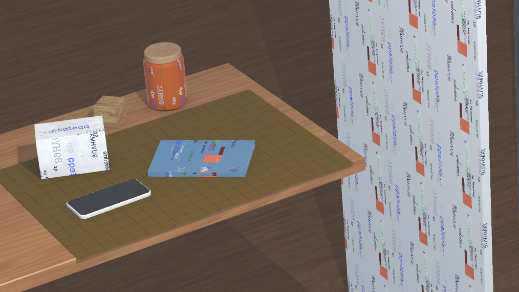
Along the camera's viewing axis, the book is 352 cm out.
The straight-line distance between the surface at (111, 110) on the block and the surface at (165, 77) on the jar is 12 cm.
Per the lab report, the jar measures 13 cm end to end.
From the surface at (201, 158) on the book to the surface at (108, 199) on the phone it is 20 cm.
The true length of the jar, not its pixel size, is 13 cm.
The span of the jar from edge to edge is 8 cm.
